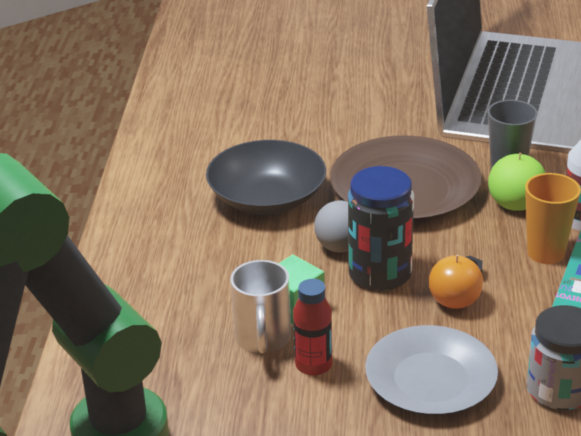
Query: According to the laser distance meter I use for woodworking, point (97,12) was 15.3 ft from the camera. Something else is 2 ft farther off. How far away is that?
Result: That comes to 17.3 ft.
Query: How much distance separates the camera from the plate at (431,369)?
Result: It's 5.4 ft away.
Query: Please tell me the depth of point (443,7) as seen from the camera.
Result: That's 6.7 ft.
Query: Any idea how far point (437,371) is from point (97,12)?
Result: I get 10.8 ft.
